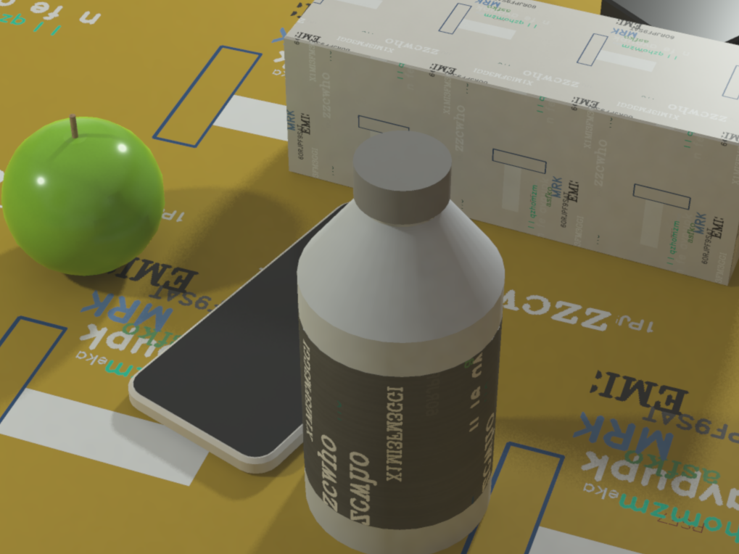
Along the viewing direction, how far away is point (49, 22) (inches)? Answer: Depth: 33.8 inches.
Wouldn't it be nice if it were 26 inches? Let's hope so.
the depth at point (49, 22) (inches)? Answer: Roughly 33.8 inches from the viewpoint.
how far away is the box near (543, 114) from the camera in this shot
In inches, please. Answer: Its depth is about 27.4 inches.
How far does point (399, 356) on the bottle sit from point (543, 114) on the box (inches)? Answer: approx 7.3 inches
